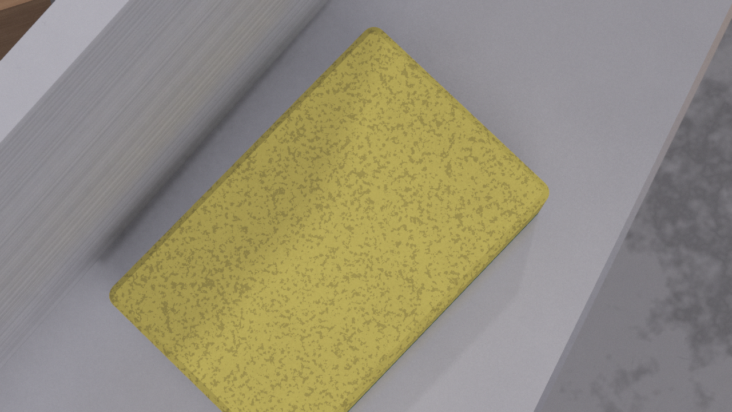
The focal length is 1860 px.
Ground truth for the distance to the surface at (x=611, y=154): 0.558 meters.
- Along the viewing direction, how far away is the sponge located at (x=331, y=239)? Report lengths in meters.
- 0.522 meters
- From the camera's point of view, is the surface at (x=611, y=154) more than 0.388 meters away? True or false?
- True
